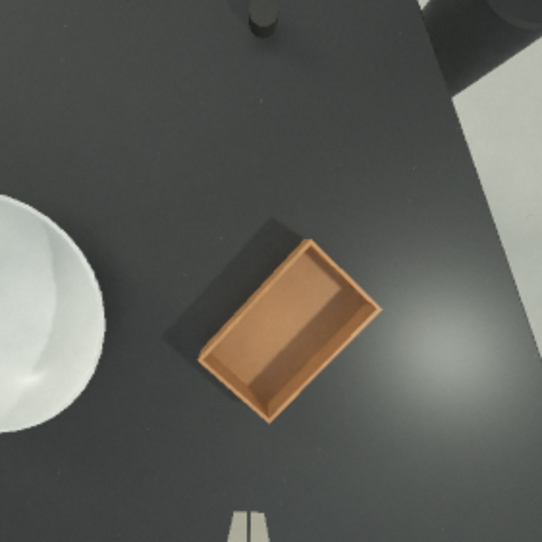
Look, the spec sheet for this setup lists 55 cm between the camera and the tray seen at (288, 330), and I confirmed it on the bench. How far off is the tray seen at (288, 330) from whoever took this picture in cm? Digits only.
55
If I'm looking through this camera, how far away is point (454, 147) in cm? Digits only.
55
